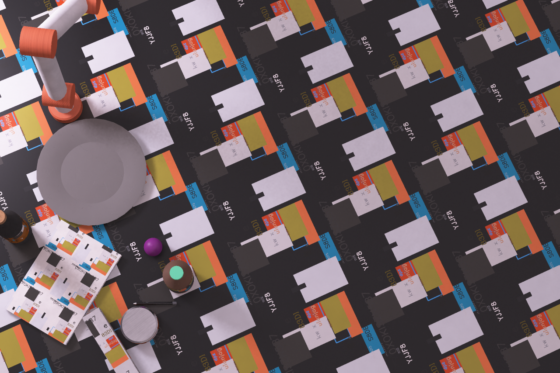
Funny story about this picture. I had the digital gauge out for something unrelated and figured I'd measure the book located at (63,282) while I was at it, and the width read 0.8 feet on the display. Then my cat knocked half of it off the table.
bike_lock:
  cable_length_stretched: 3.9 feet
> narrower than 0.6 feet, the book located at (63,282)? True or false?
false
